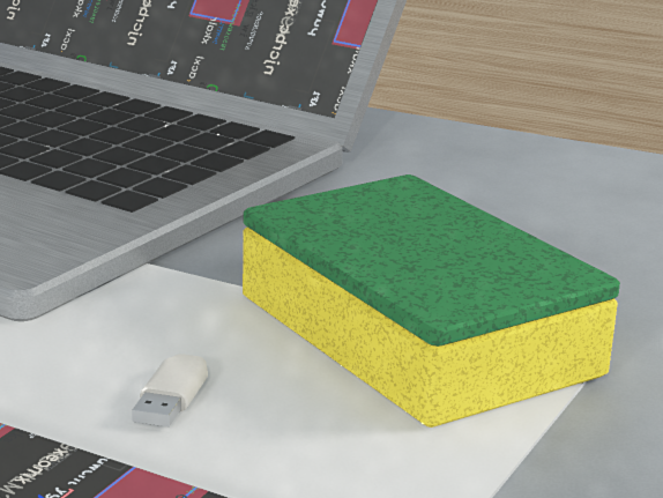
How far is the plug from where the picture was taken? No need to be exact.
48 cm
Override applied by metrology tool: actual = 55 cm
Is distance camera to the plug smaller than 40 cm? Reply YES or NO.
NO
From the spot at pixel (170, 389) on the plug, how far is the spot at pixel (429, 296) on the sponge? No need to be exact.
10 cm
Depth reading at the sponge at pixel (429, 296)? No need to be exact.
55 cm
